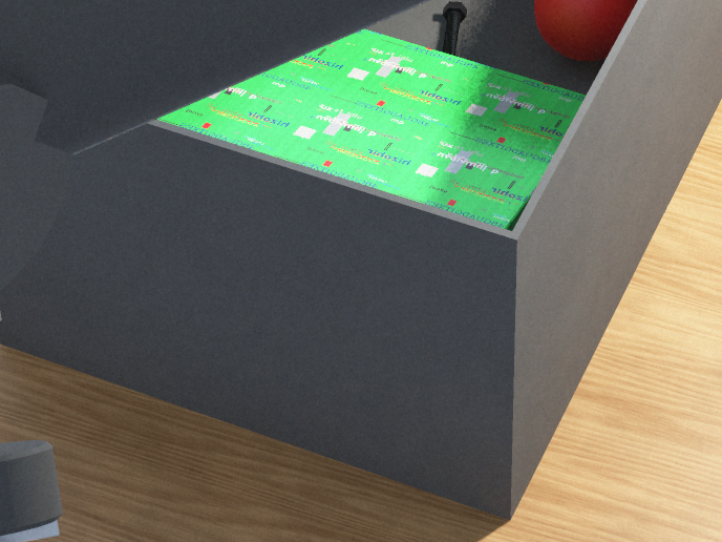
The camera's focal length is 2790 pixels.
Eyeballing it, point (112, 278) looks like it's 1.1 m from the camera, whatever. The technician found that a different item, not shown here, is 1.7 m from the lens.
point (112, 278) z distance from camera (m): 1.43
